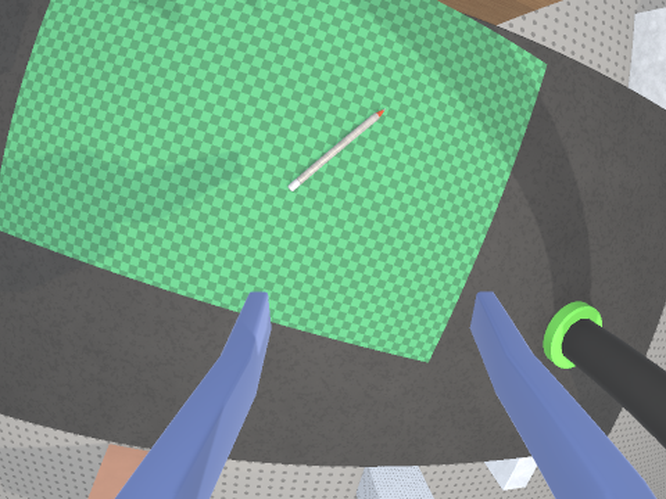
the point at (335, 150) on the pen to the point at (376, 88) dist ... 7.3 cm
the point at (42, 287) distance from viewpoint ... 38 cm
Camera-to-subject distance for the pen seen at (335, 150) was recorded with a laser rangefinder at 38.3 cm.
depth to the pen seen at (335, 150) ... 38.3 cm
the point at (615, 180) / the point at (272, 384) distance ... 47.8 cm
